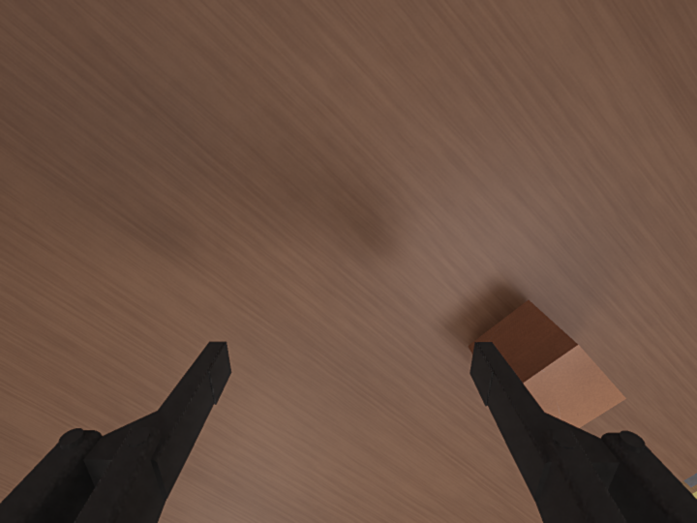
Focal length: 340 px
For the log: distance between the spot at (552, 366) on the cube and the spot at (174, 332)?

~17.8 cm

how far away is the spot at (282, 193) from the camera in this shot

~15.2 cm

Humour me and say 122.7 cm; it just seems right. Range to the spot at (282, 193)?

~15.2 cm

